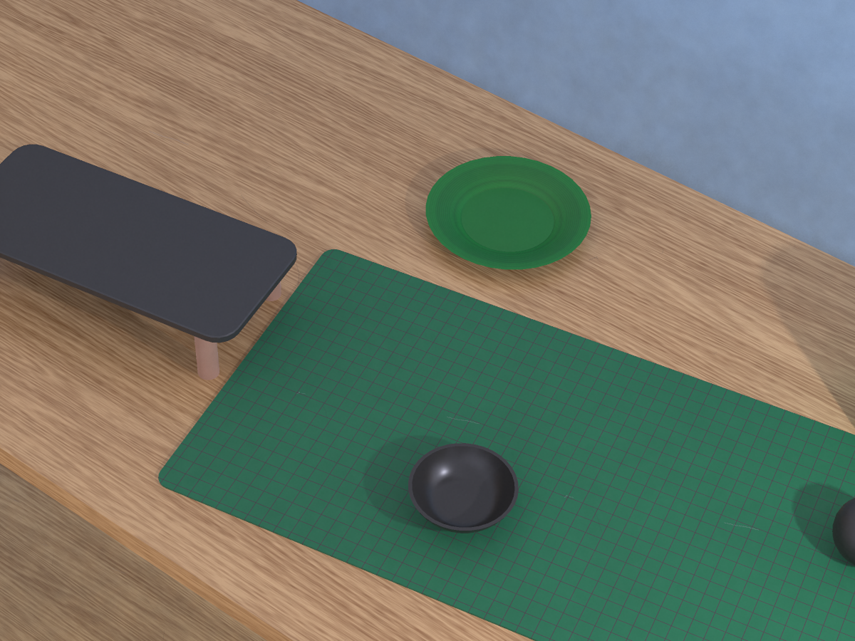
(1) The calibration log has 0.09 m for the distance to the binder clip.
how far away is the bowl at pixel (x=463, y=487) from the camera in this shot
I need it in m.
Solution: About 1.4 m.
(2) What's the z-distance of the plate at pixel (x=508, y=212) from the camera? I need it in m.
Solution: About 1.63 m.
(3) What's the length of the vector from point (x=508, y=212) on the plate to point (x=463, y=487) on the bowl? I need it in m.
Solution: About 0.33 m.
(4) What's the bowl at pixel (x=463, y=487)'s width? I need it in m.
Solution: About 0.09 m.
